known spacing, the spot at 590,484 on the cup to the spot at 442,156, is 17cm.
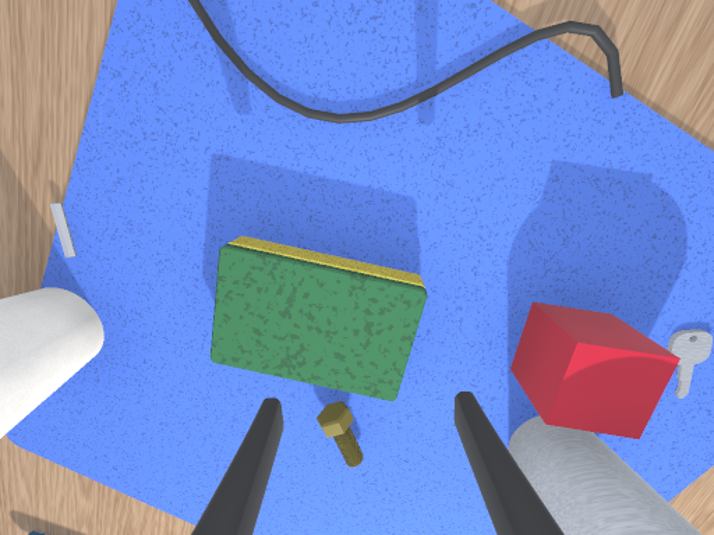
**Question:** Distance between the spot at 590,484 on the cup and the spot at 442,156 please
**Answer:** 17cm.

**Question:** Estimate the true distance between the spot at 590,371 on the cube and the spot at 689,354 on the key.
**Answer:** 9.1cm.

